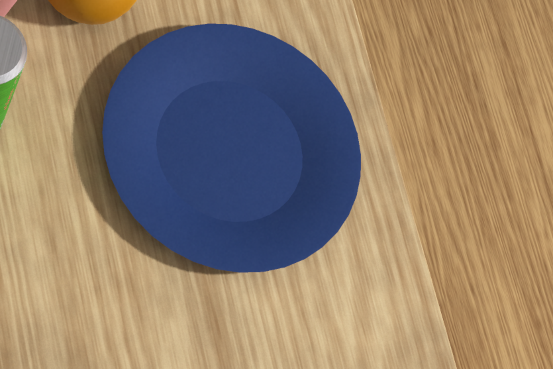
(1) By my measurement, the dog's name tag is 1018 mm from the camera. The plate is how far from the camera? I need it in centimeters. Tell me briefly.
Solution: The plate sits 113.3 cm from the camera.
